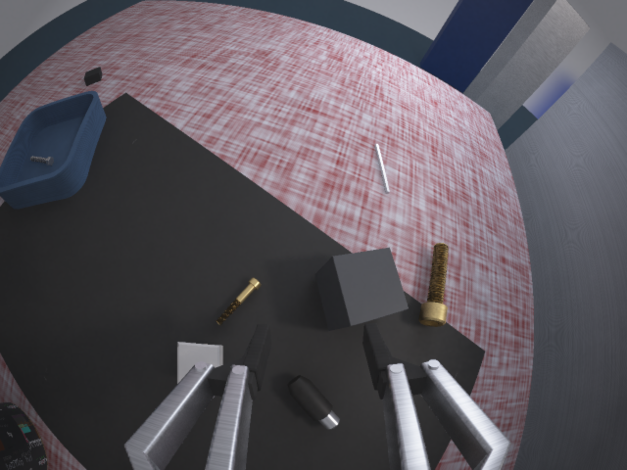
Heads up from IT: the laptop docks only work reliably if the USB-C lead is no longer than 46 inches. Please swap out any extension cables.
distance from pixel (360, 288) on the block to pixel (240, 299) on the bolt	3 inches
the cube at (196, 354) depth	5 inches
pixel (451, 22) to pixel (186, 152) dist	106 inches
